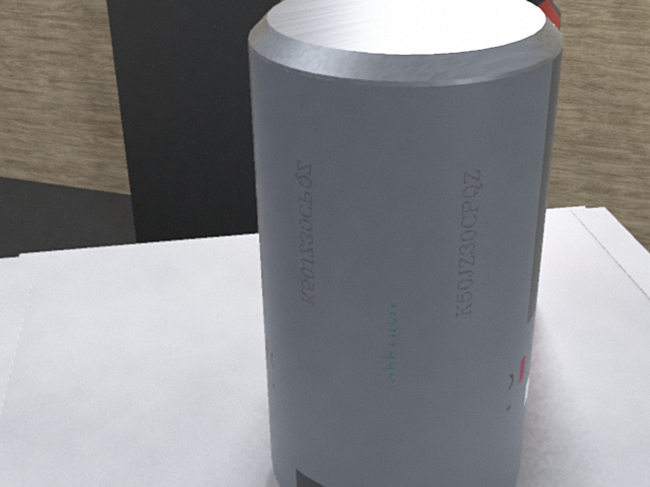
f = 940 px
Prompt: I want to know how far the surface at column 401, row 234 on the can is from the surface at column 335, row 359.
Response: 3.5 cm

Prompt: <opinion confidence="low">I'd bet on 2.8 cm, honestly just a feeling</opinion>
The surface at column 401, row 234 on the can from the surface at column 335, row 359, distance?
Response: 3.5 cm

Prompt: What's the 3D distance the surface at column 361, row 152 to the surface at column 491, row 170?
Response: 2.6 cm

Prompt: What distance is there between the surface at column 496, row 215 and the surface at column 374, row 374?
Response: 4.3 cm

